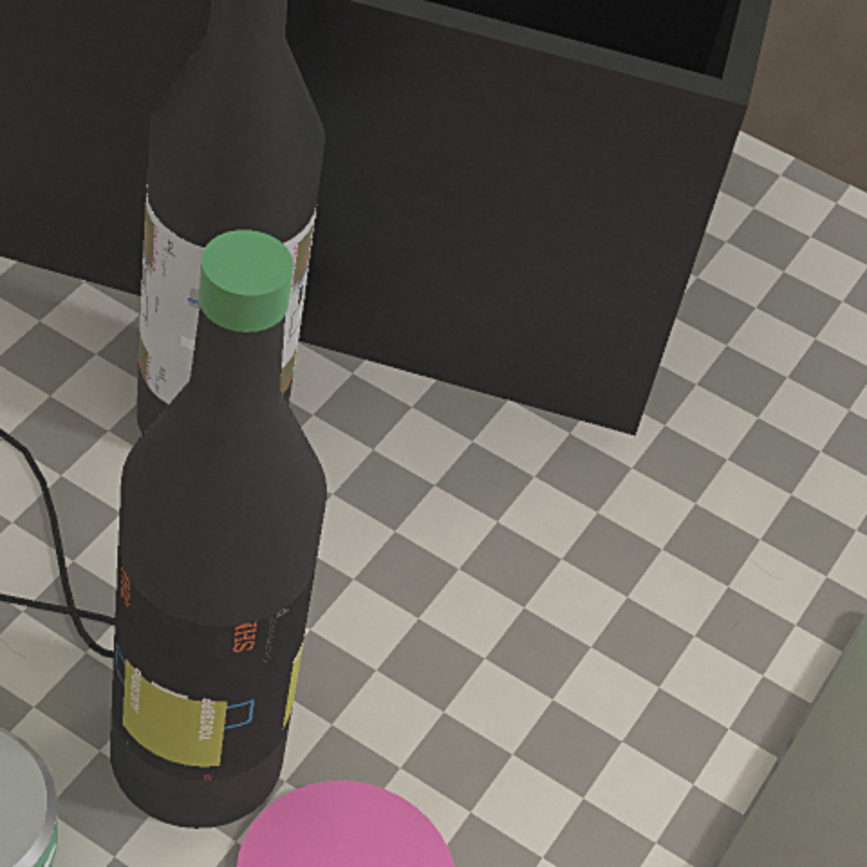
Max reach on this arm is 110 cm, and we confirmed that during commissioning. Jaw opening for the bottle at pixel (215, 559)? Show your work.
Distance ~ 72.4 cm
Edge pixels: (120, 524), (321, 533)
Span in pixels = sqrt((321 - 120)**2 + (533 - 524)**2) = 201 px
Focal length ~ 1990 px
Actual span = distance * span in pixels / focal length = 72.4 * 201 / 1990 = 7.3 cm
